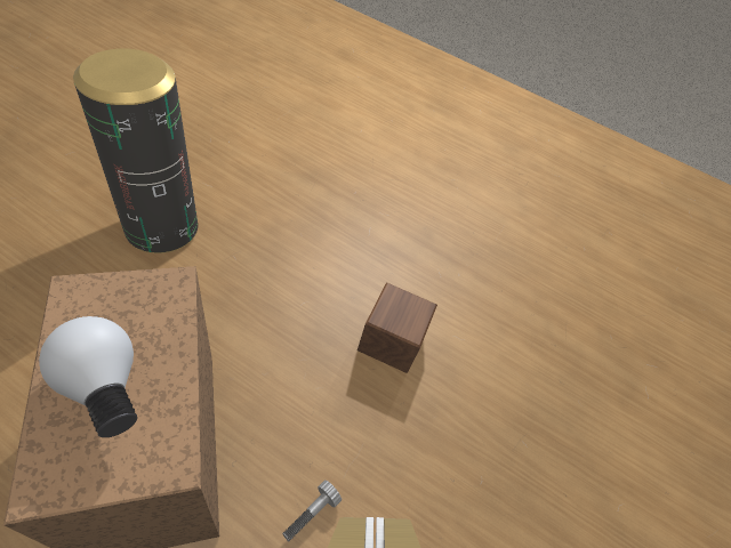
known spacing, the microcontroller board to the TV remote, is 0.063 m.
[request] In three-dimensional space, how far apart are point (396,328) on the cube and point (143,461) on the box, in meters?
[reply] 0.169
